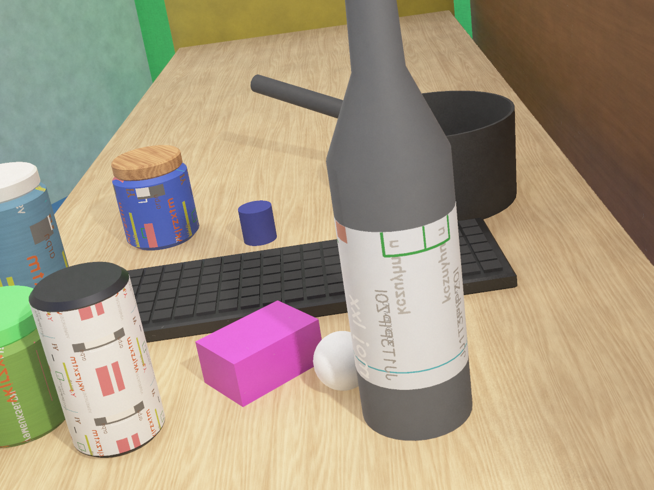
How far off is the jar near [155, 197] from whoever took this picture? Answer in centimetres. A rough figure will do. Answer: 90 cm
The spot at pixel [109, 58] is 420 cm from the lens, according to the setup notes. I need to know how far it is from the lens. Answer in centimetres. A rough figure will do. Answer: 420 cm
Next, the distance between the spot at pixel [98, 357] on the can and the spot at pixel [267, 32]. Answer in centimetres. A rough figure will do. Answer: 152 cm
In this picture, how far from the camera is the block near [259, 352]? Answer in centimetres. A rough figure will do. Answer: 63 cm
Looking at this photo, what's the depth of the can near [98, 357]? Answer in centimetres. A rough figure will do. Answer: 57 cm
